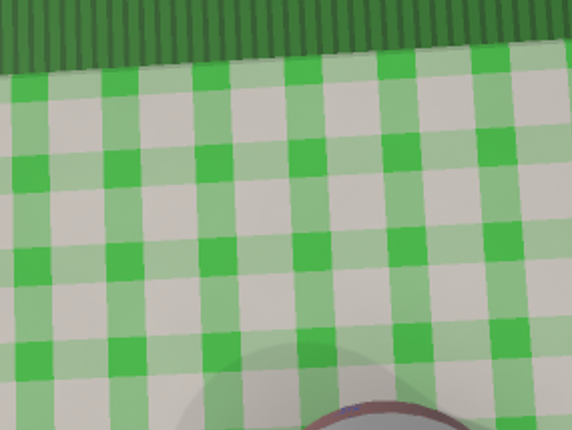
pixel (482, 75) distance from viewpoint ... 260 millimetres
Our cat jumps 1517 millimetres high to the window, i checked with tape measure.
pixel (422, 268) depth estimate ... 256 millimetres
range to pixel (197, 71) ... 270 millimetres
